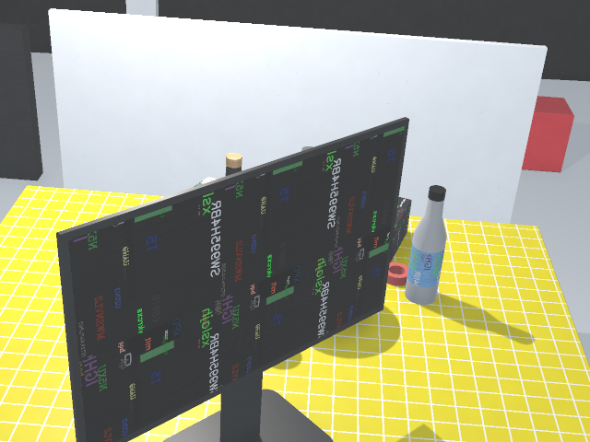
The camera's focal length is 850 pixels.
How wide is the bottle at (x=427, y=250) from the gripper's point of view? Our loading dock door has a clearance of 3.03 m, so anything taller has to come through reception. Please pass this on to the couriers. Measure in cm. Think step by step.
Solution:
Distance: about 155.4 cm
Edges: (412, 242), (445, 247)
Size in the image = sqrt((445 - 412)^2 + (247 - 242)^2) = 33 px
Physical size = distance * size in the image / focal length = 155.4 * 33 / 850 = 6.0 cm
